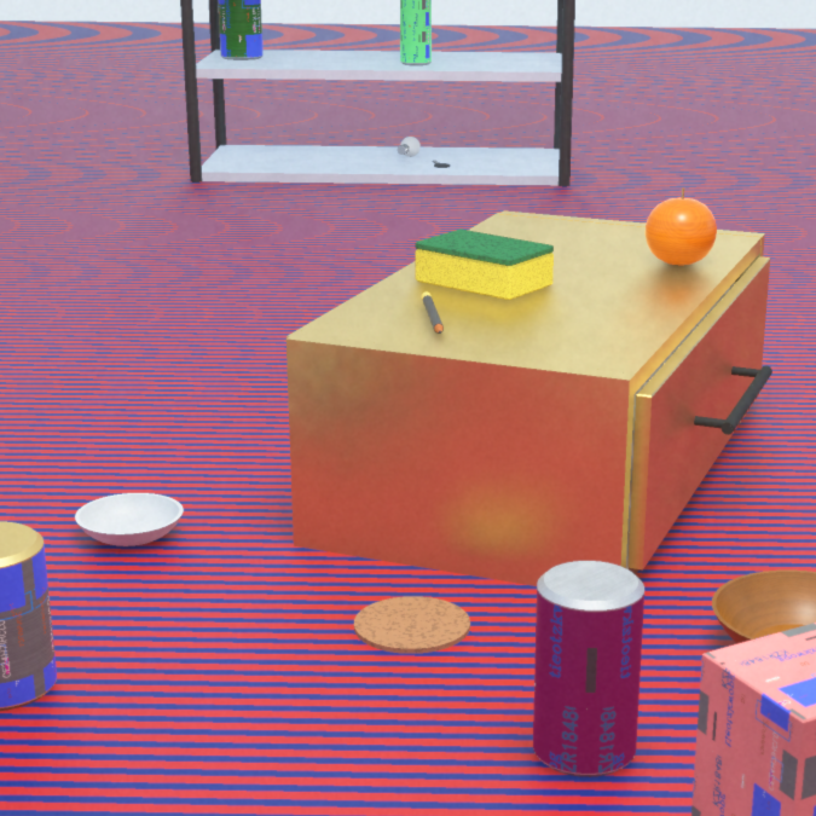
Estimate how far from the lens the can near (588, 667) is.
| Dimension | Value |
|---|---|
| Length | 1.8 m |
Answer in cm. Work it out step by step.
1.8 m can't be right, so I'll go by the picture.
Real span ≈ 13.4 cm
Opposite edges: (583, 776), (591, 561)
Span in the image = sqrt((591 - 583)^2 + (776 - 561)^2) = 215 px
Focal length ≈ 1610 px
Distance = focal length * real span / span in the image = 1610 * 13.4 / 215 = 100.3 cm
